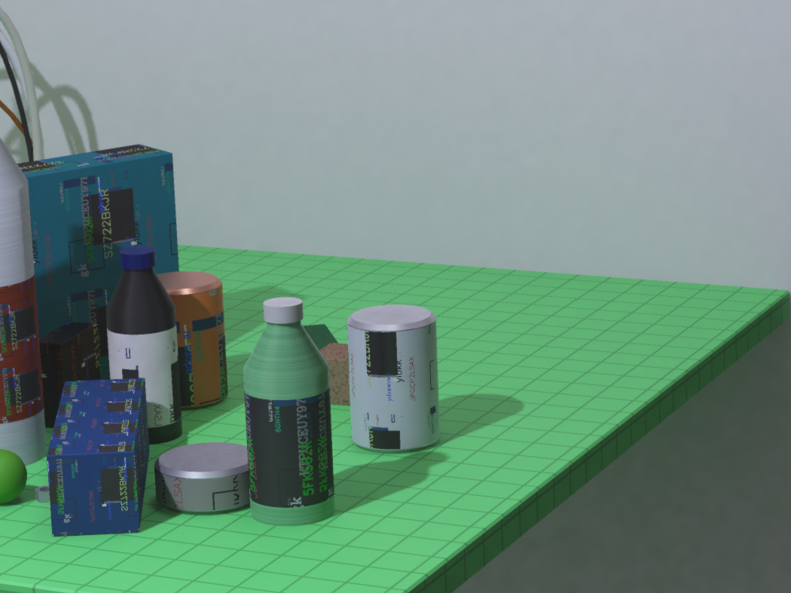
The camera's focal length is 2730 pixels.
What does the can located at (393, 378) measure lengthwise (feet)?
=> Approx. 0.4 ft
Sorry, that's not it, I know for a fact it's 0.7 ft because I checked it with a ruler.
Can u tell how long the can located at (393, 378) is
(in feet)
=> 0.7 ft
